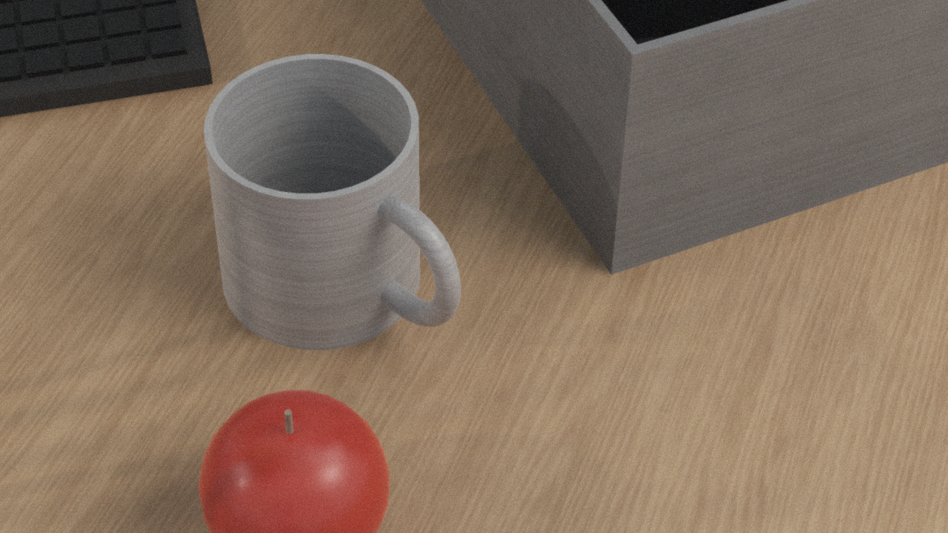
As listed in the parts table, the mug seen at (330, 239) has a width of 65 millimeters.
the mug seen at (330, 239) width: 65 millimeters
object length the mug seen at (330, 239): 94 millimeters
